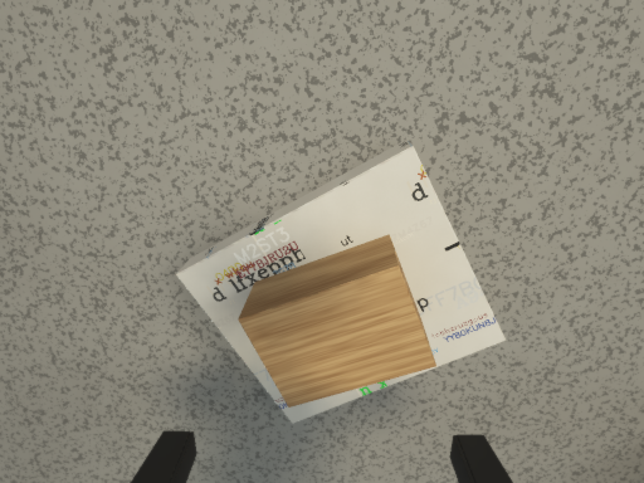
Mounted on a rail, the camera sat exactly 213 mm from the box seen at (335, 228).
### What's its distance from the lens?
213 mm.

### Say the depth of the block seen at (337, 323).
189 mm.

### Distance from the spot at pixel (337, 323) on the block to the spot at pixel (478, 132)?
130 mm.

